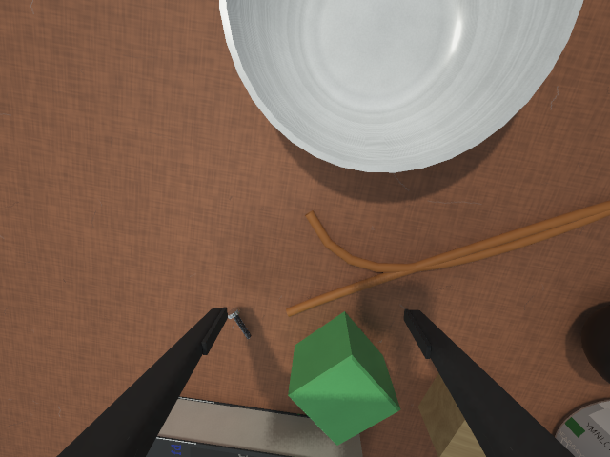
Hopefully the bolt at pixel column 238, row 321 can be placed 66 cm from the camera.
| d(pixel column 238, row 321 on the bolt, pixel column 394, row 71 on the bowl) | 18 cm |
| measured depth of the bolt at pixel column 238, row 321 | 18 cm |
